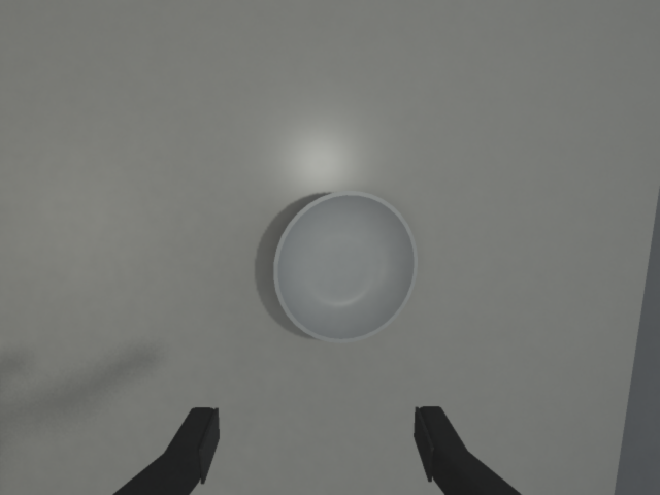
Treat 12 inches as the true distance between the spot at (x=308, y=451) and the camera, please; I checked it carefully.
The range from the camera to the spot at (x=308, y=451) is 12 inches.
